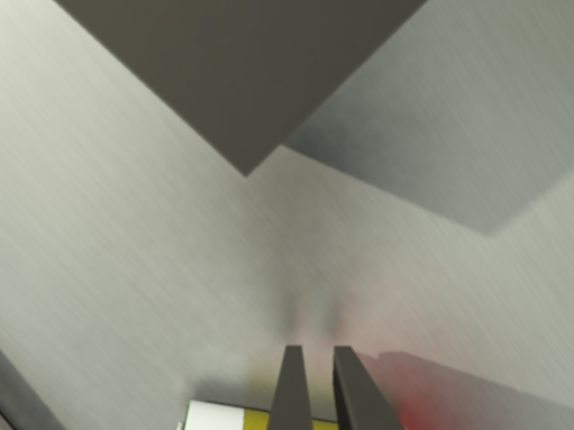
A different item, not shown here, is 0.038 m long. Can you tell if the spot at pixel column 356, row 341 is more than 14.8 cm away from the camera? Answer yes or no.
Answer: no
